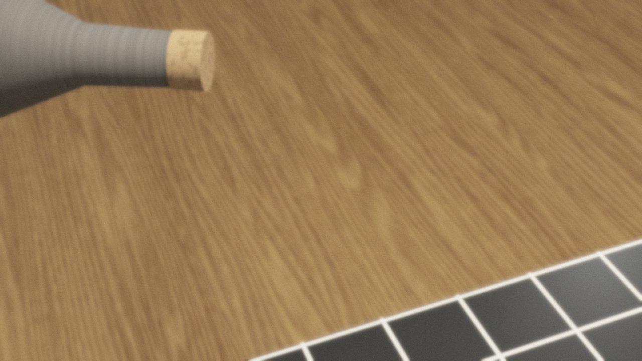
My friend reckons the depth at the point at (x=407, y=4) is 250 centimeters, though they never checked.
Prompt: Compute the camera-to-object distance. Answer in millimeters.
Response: 2932

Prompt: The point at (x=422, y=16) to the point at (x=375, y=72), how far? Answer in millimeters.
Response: 376

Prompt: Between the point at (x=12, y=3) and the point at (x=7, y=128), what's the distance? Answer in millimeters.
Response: 2114

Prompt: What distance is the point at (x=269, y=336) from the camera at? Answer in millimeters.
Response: 1801

